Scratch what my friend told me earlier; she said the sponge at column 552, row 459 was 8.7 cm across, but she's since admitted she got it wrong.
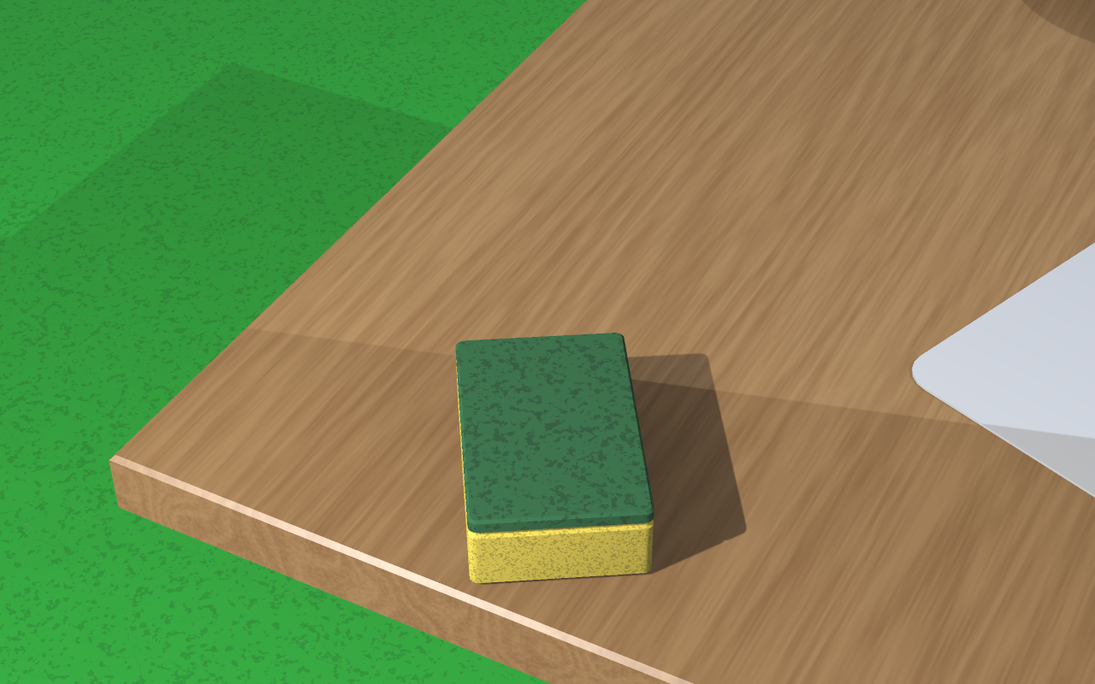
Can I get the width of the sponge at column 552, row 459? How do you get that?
Depth ~ 67.1 cm
Edges: (462, 462), (643, 451)
Apparent span = sqrt((643 - 462)**2 + (462 - 451)**2) = 181 px
Focal length ~ 1890 px
Real span = depth * apparent span / focal length = 67.1 * 181 / 1890 = 6.4 cm
